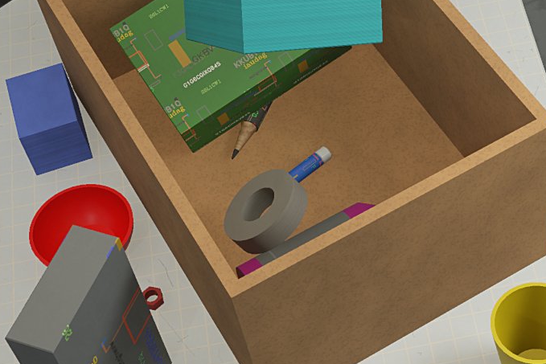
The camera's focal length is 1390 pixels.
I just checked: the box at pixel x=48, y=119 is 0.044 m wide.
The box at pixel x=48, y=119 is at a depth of 0.978 m.
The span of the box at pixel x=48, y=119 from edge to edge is 0.044 m.
